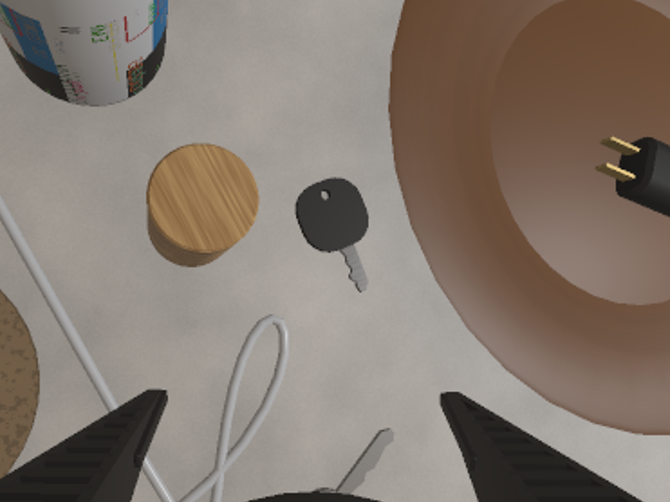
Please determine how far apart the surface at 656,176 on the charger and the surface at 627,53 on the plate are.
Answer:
Measured point to point, the surface at 656,176 on the charger and the surface at 627,53 on the plate are 69 millimeters apart.
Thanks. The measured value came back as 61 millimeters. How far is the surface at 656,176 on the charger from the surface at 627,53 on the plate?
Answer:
Measured point to point, the surface at 656,176 on the charger and the surface at 627,53 on the plate are 61 millimeters apart.
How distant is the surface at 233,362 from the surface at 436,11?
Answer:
A string stretched from the surface at 436,11 to the surface at 233,362 would measure 141 millimeters.
